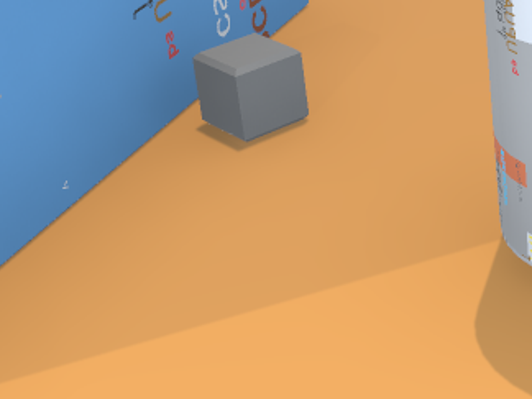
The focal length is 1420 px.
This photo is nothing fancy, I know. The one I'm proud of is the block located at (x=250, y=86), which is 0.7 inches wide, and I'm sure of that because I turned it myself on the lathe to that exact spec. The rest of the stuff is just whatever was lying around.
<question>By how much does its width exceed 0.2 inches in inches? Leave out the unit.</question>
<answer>0.5</answer>
